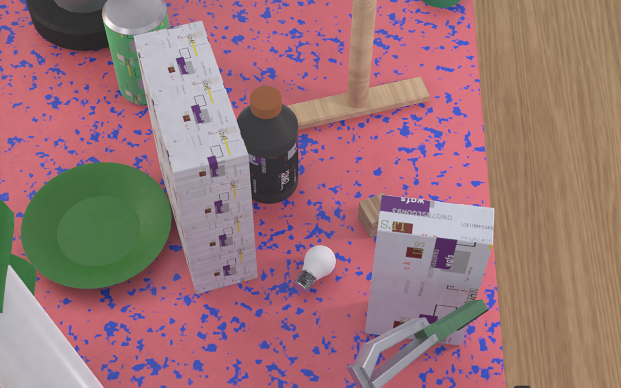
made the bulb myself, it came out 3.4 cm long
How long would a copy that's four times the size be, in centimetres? 13.6 cm
